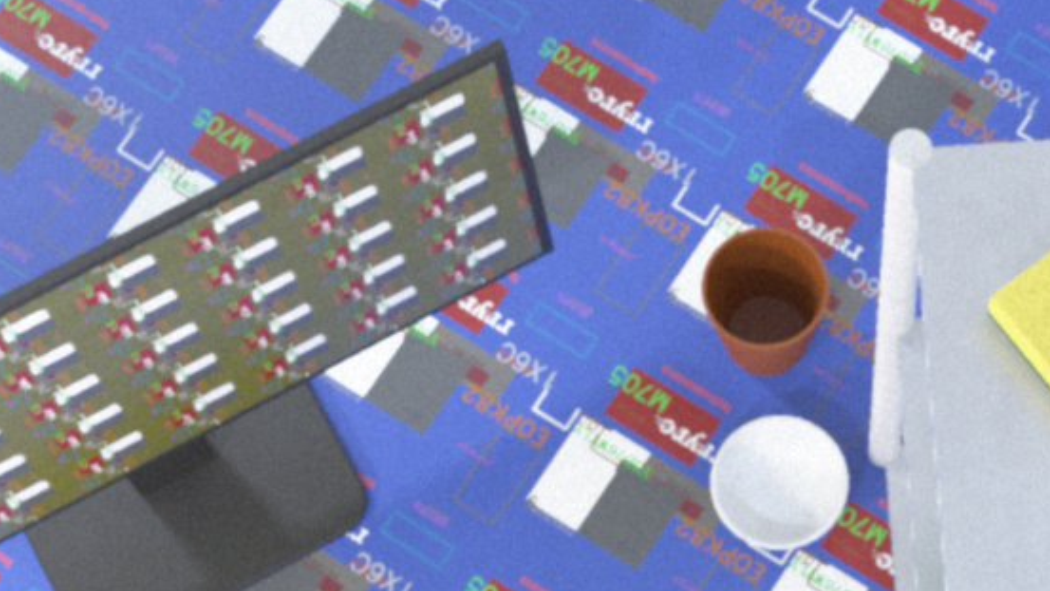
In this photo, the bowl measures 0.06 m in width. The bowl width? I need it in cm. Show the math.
True span = 6.0 cm (your figure)
Answer: 6.0 cm
